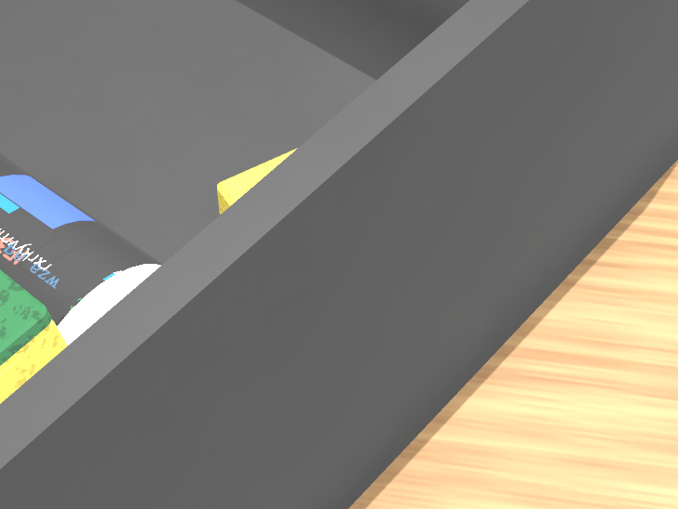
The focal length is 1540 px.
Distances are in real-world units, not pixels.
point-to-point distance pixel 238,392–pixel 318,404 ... 5.2cm
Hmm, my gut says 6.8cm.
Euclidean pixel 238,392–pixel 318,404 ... 5.2cm
